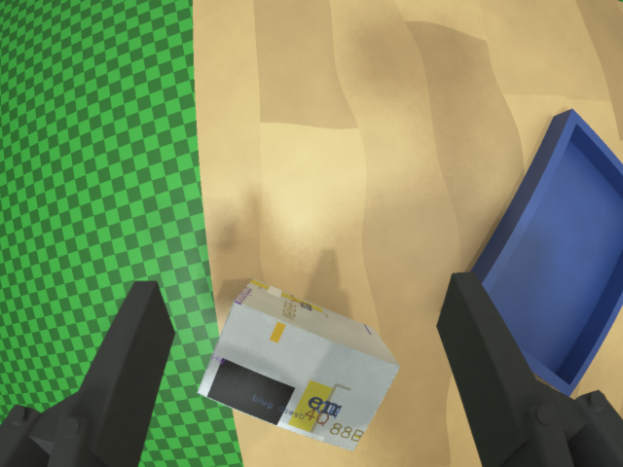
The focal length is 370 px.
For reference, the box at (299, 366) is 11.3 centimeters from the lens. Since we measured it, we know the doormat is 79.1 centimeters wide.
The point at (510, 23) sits 16 centimeters from the camera.
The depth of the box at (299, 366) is 11.3 centimeters.
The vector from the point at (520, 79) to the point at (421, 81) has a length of 5.8 centimeters.
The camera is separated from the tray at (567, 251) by 16.1 centimeters.
